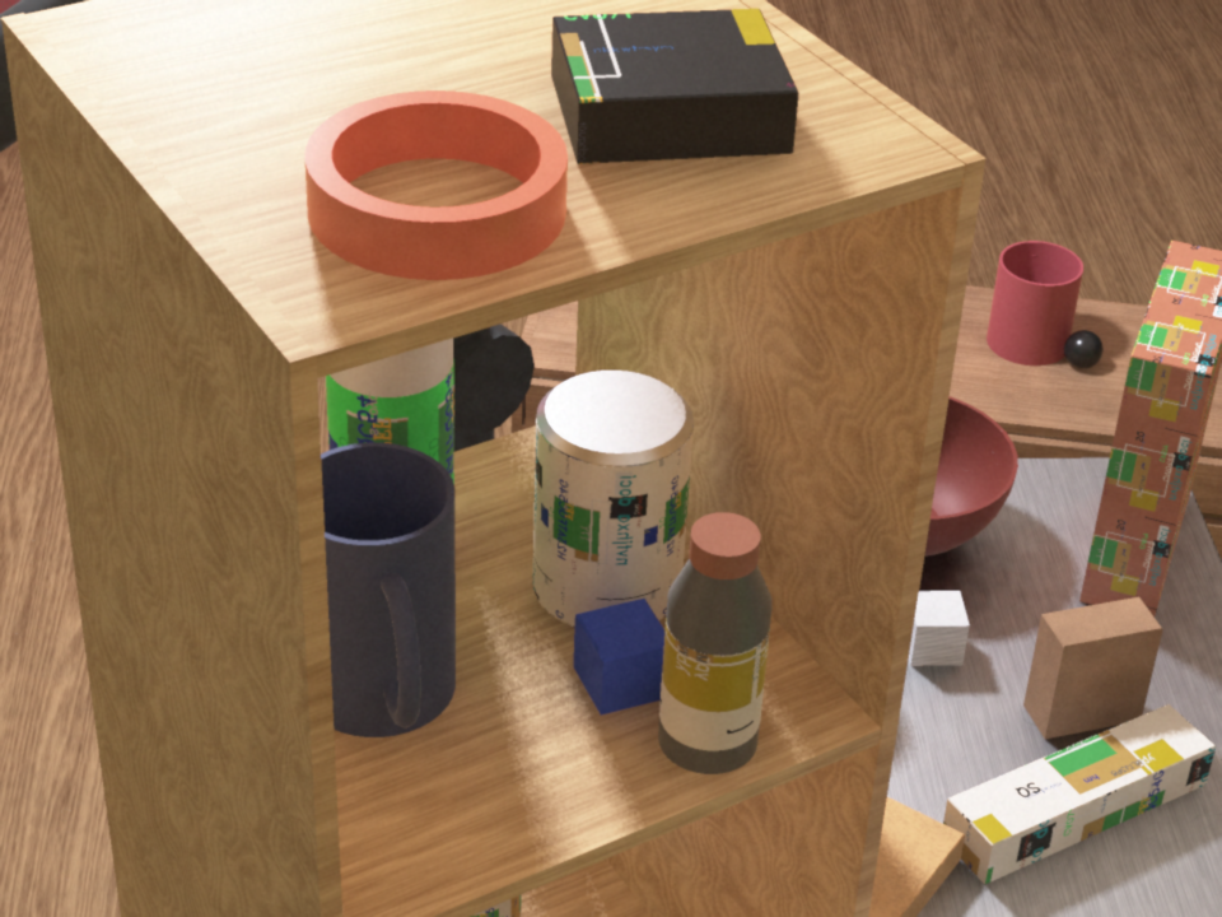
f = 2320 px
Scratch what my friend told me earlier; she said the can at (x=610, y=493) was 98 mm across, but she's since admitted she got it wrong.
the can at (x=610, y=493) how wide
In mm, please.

72

